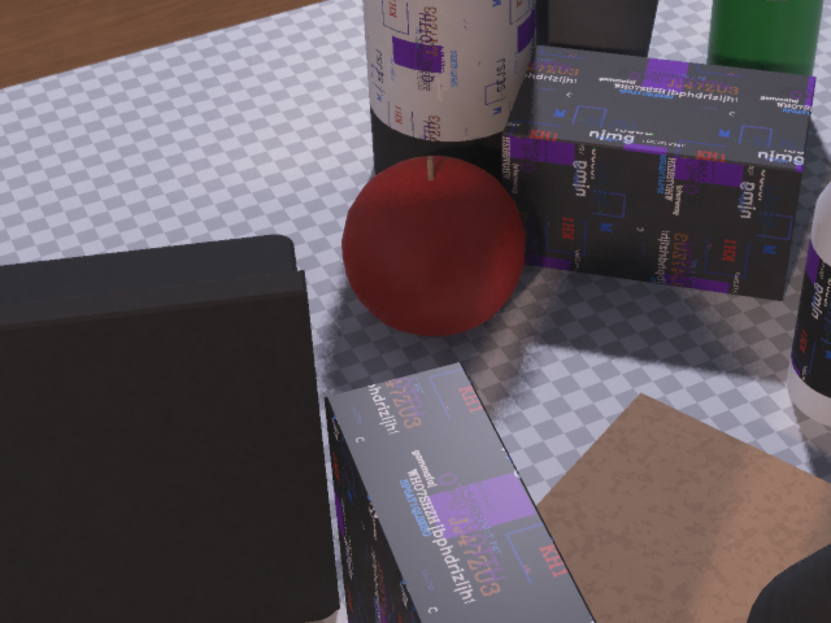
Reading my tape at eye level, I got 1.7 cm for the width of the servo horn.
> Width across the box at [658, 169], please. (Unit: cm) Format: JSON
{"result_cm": 12.2}
